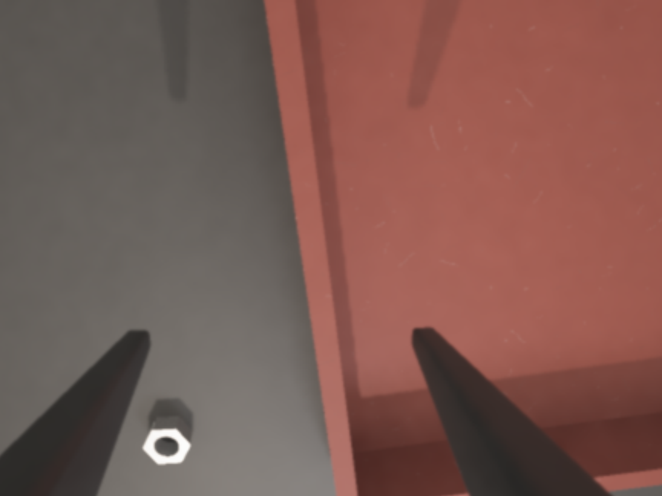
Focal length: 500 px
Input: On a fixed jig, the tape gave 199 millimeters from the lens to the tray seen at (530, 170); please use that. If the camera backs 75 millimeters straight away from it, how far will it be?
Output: 274 millimeters
